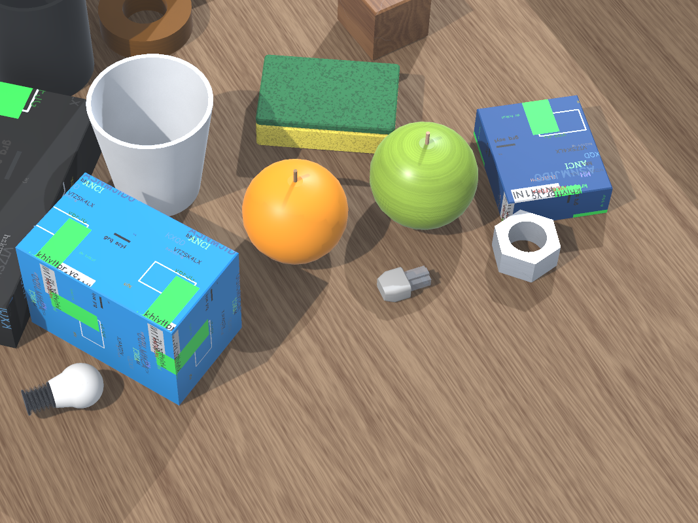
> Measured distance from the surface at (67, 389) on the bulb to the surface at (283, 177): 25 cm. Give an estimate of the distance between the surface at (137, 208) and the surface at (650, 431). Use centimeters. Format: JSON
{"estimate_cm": 45}
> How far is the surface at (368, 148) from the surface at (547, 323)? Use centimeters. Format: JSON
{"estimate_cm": 23.5}
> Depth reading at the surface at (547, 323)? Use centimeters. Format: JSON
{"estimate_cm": 141.5}
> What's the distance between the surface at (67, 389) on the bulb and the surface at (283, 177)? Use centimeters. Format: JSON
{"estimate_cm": 25}
